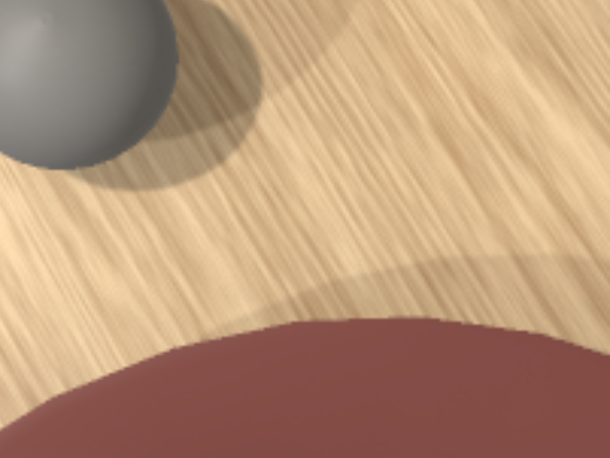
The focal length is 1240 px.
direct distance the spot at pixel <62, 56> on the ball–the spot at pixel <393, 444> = 85 mm
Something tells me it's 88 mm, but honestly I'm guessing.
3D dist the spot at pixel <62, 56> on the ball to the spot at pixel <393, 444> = 85 mm
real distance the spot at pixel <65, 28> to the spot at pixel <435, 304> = 85 mm
